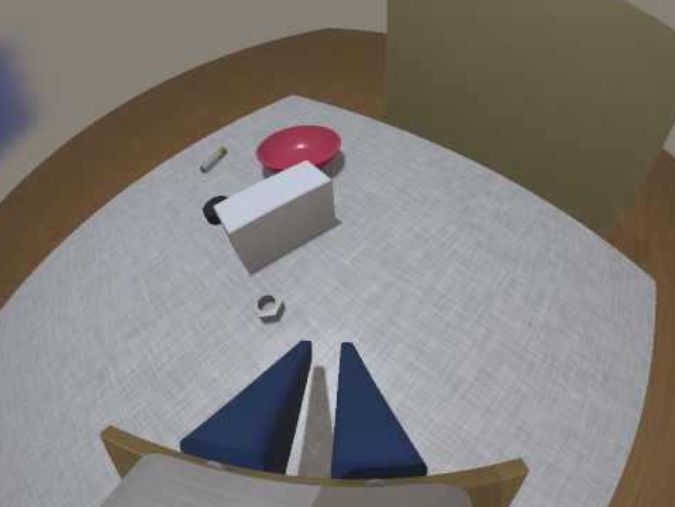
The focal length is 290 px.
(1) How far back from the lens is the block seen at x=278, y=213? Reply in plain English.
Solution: The camera is separated from the block seen at x=278, y=213 by 19.4 centimeters.
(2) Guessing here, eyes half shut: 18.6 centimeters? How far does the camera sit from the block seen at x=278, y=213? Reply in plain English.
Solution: The camera is separated from the block seen at x=278, y=213 by 19.4 centimeters.
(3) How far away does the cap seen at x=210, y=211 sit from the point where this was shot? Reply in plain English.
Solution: In camera coordinates, the cap seen at x=210, y=211 has a depth of 24.6 centimeters.
